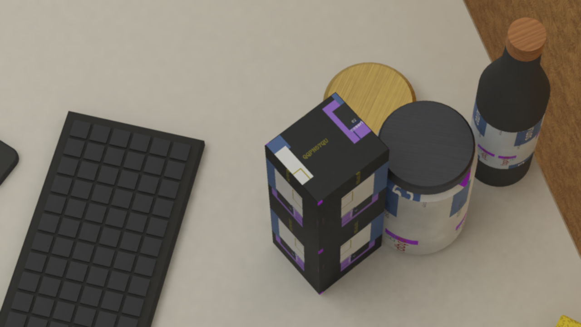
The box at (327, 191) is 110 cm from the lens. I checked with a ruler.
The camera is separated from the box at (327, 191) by 110 cm.
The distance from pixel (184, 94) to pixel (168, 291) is 18 cm.
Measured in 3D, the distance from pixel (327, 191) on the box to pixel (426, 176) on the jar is 10 cm.
